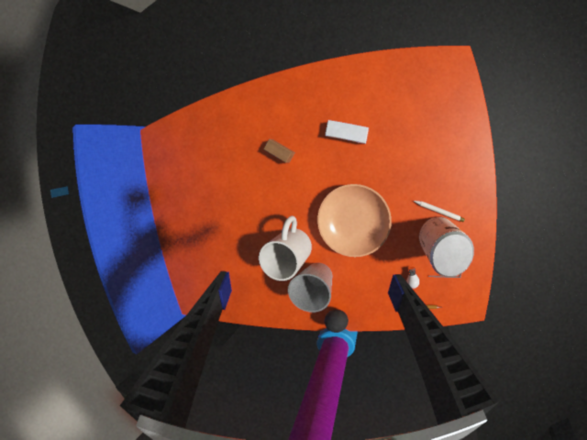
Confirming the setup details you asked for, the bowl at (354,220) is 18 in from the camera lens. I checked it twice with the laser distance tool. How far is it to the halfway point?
Going by the figure you gave, it's 9 in.
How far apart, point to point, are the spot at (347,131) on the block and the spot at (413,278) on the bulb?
I get 11.8 in.
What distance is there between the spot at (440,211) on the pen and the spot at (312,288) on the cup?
Straight line: 11.8 in.
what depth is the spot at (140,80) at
51.2 in.
